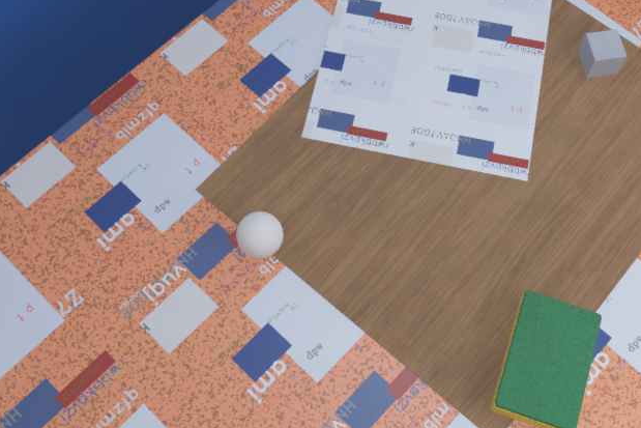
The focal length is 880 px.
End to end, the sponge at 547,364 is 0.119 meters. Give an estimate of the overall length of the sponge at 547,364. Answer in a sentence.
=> The true length of the sponge at 547,364, not its pixel size, is 0.119 meters.
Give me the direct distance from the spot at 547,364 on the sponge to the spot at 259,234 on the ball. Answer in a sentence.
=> Measured point to point, the spot at 547,364 on the sponge and the spot at 259,234 on the ball are 0.298 meters apart.
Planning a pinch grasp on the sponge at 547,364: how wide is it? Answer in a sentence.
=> For the sponge at 547,364, the width is 0.079 meters.
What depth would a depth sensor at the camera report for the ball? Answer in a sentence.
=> The ball sits 0.856 meters from the camera.
